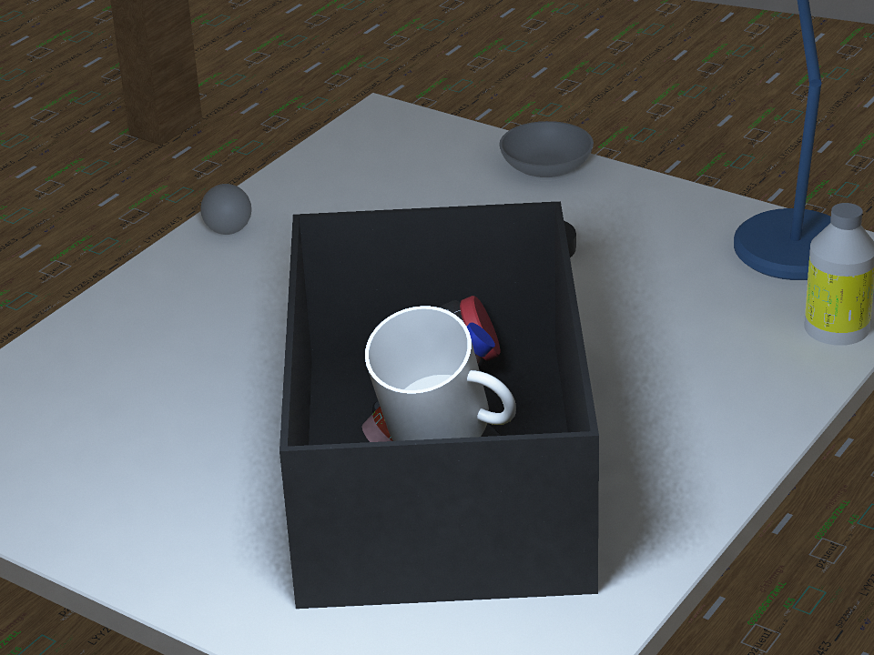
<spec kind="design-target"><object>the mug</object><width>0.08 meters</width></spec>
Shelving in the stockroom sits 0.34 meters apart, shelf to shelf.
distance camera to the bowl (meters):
2.37
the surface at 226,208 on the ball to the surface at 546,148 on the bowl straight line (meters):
0.41
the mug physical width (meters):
0.09
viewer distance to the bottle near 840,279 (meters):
1.98
